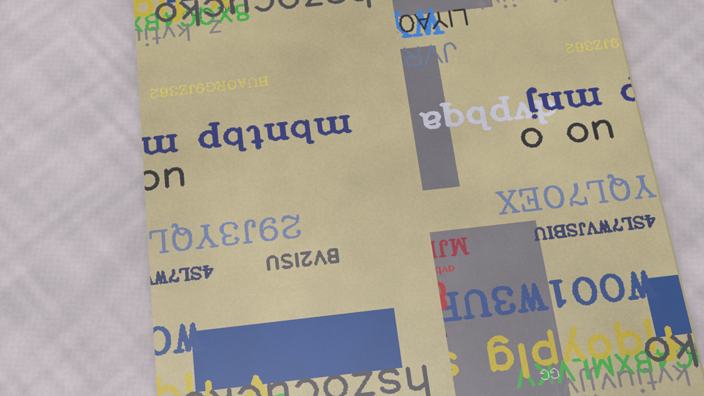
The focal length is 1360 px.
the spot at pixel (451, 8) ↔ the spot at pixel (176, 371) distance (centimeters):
16.3
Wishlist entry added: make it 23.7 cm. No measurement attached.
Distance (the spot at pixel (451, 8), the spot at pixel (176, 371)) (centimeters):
16.3
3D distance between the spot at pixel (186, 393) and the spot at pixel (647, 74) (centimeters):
20.4
